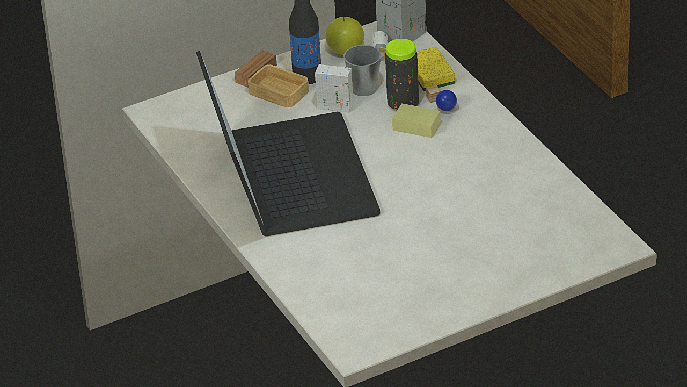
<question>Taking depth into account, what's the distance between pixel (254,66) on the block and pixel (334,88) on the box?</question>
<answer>21 cm</answer>
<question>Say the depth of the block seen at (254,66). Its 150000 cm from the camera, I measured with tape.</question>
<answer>150000 cm can't be right. It looks like about 544 cm.</answer>
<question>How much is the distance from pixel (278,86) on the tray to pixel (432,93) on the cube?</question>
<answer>32 cm</answer>
